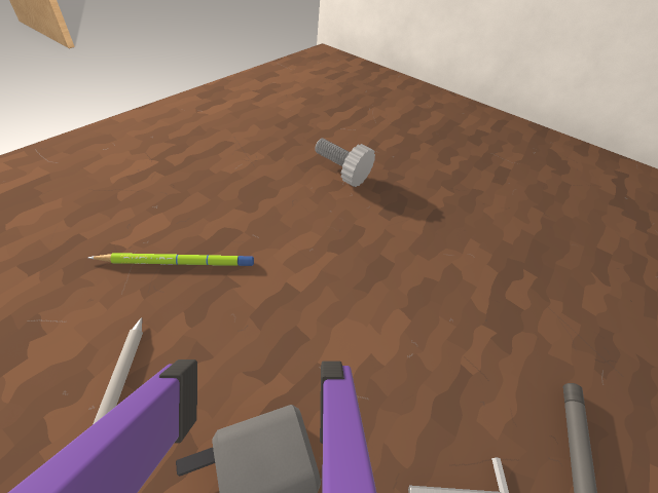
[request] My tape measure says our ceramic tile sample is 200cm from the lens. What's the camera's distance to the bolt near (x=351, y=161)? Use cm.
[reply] 31.8 centimeters
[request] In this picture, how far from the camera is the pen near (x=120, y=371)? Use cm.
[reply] 19.6 centimeters
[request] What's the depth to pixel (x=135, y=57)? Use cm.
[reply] 206.7 centimeters
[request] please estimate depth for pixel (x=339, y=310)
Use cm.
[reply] 24.6 centimeters
